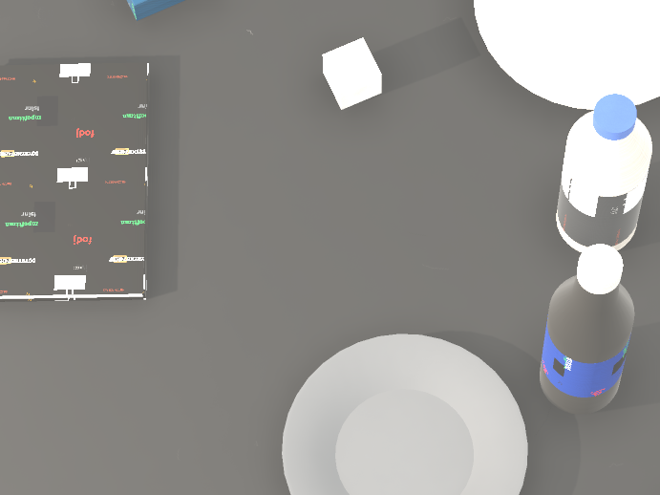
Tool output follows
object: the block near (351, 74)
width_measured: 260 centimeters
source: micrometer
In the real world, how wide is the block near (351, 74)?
260 centimeters can't be right. It looks like about 4 centimeters.
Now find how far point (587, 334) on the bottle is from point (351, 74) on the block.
approximately 33 centimeters
